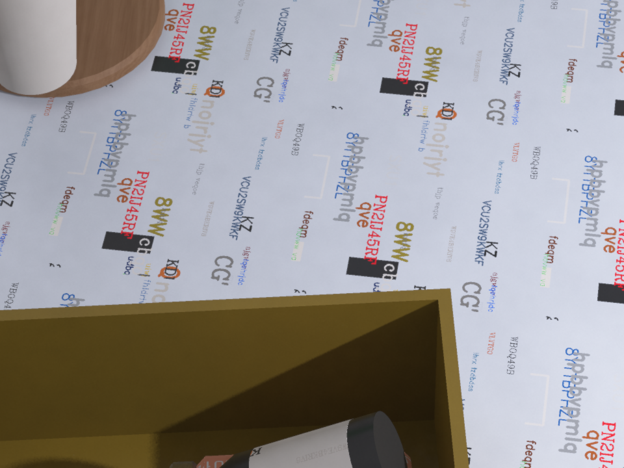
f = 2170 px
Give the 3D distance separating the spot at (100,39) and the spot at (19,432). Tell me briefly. It comes to 32.2 centimeters.
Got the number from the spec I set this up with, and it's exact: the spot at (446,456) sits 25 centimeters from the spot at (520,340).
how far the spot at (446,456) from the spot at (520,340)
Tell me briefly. From what you told me, 25 centimeters.
